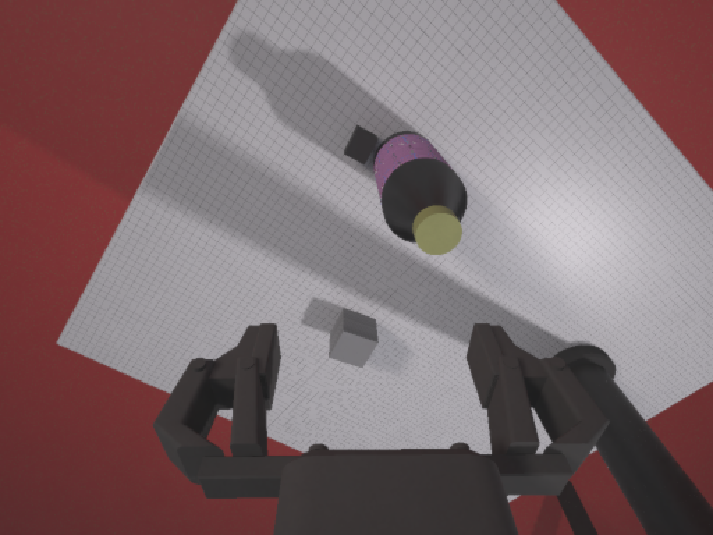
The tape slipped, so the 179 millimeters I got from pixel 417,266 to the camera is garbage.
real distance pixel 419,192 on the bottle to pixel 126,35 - 1255 millimeters.
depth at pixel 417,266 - 454 millimeters.
